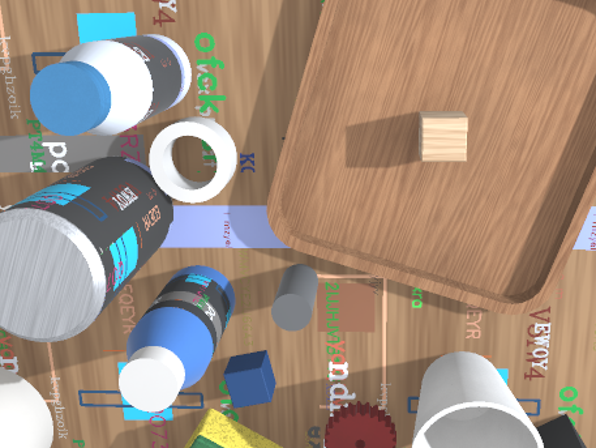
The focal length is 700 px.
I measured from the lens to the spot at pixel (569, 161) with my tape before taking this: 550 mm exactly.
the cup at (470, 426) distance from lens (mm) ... 618
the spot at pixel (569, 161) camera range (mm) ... 550
